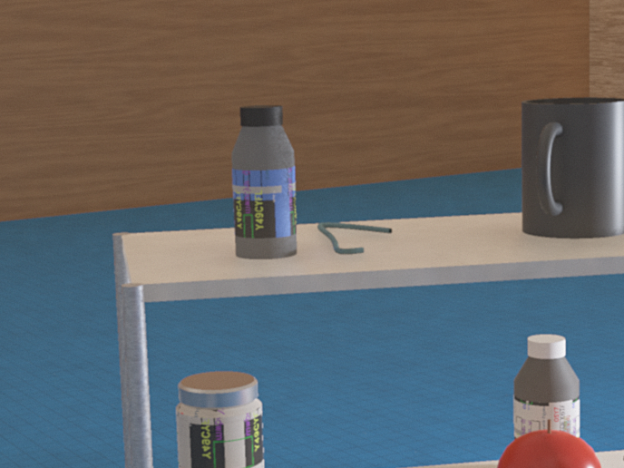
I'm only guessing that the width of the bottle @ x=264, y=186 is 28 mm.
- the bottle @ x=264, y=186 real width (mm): 42
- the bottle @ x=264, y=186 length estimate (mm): 106
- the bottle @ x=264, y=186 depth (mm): 985
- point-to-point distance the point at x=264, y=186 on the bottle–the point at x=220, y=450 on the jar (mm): 208
